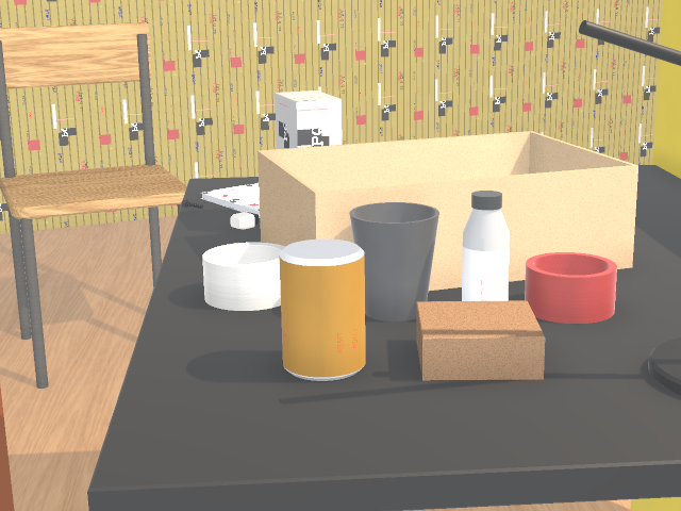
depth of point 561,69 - 4866 mm
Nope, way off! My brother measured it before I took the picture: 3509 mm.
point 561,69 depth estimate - 3509 mm
